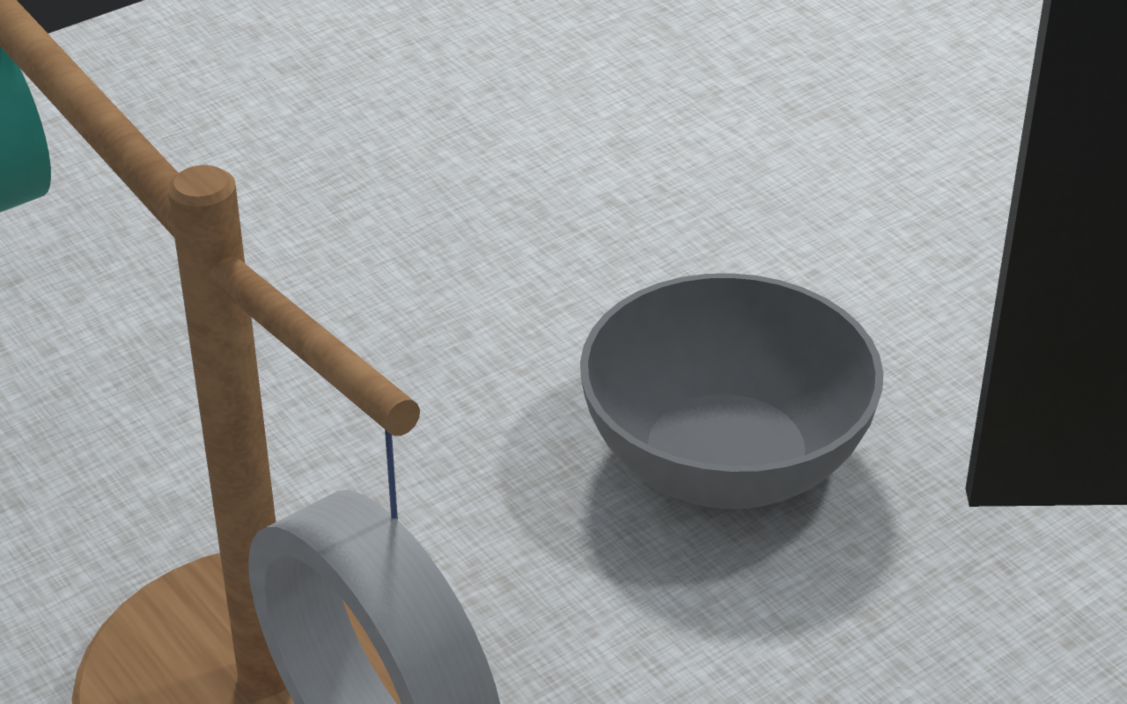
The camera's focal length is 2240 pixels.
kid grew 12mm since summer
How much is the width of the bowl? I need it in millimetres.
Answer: 111mm
